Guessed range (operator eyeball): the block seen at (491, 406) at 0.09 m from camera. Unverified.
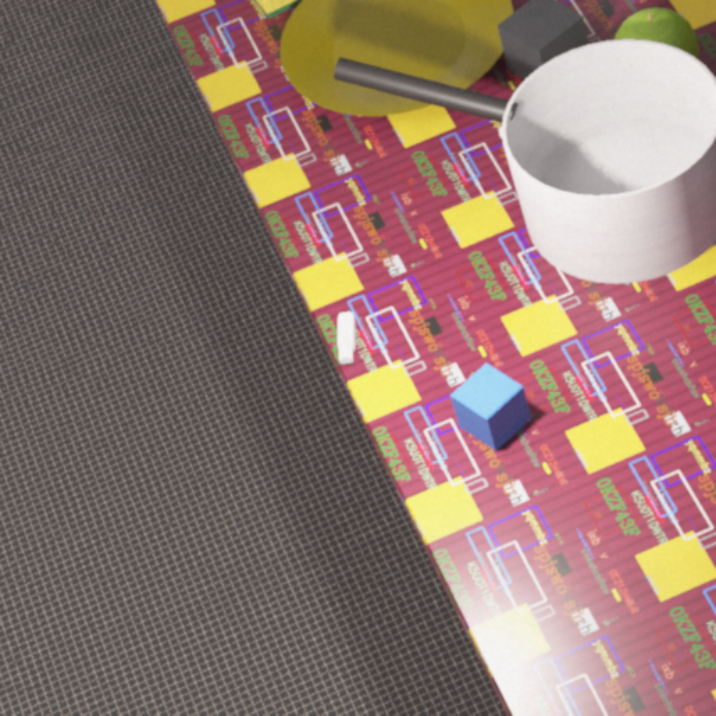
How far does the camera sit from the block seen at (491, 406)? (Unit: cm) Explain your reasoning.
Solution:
Actual size ~ 6.3 cm
Opposite edges: (465, 380), (516, 432)
Apparent size = sqrt((516 - 465)**2 + (432 - 380)**2) = 73 px
Focal length ~ 2930 px
Distance = focal length * actual size / apparent size = 2930 * 6.3 / 73 = 252.9 cm
